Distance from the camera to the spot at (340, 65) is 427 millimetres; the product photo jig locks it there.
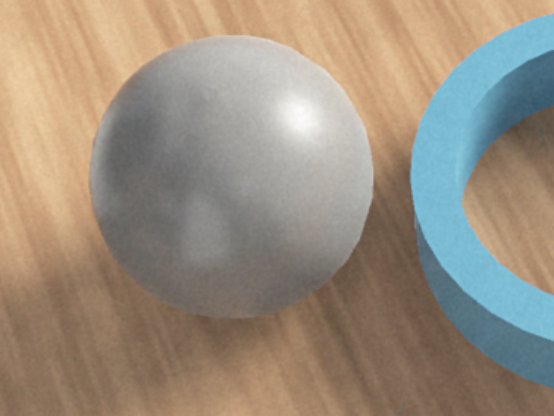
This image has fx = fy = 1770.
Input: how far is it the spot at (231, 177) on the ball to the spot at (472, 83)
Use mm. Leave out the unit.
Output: 73
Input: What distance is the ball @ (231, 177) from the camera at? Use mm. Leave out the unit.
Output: 347
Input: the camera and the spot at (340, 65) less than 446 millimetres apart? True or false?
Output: True.
